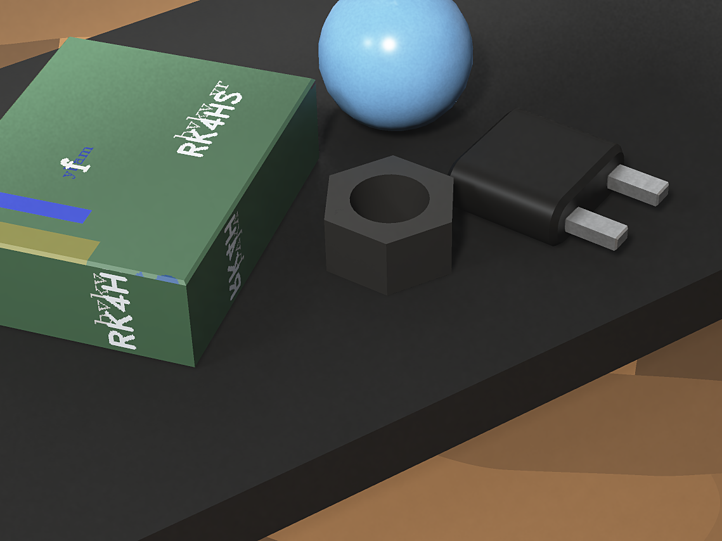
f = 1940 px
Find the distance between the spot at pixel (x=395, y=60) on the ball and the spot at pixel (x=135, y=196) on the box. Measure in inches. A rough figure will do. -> About 3 in.
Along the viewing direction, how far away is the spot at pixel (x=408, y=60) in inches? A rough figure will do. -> About 20 in.
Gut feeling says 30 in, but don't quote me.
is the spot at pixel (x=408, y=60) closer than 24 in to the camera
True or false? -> True.
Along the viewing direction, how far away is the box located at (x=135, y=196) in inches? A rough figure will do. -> About 19 in.
